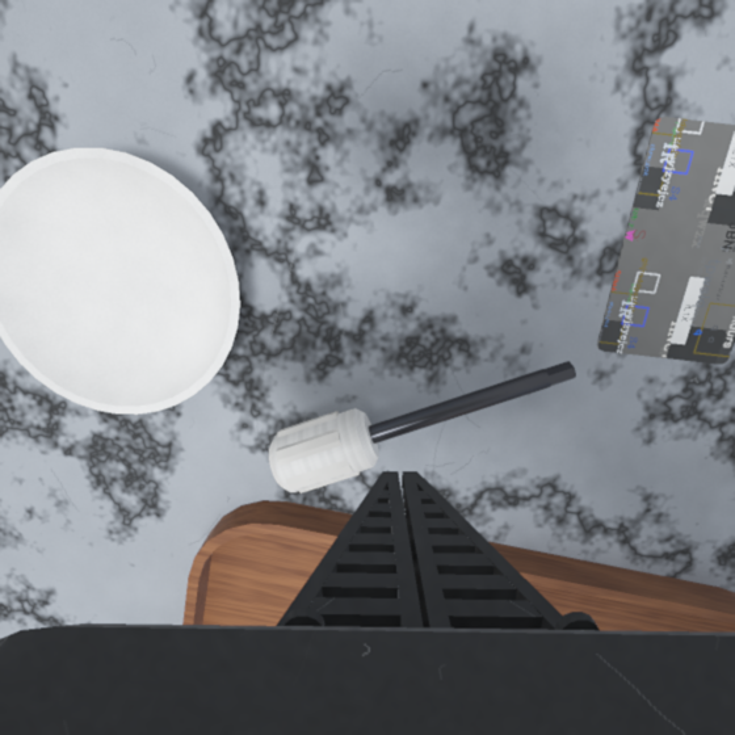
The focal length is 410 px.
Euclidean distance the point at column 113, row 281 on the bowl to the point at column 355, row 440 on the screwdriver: 11.4 cm
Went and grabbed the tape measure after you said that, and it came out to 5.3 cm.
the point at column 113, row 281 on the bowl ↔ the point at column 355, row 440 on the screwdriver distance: 5.3 cm
